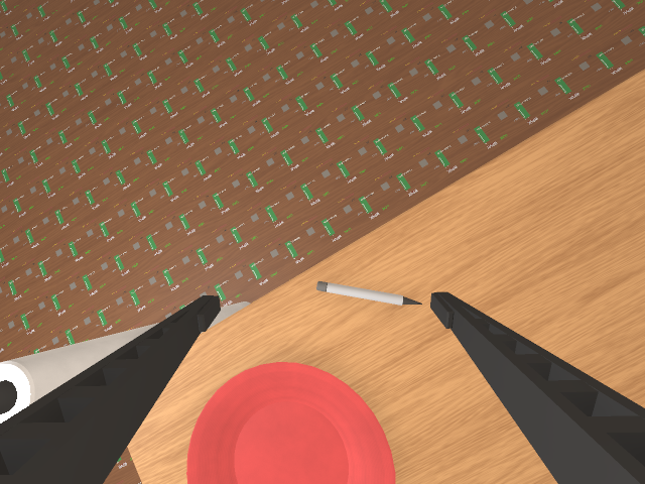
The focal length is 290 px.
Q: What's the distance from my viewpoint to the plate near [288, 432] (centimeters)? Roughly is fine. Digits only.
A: 34
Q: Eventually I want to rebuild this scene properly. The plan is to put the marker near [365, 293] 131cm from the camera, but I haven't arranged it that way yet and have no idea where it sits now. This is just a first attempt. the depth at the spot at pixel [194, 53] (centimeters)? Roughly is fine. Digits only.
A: 134
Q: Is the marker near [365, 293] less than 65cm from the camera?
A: Yep.
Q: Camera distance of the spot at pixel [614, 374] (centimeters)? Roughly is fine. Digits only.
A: 31
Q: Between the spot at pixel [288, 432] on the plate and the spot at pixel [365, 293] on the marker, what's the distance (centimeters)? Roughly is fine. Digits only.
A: 19
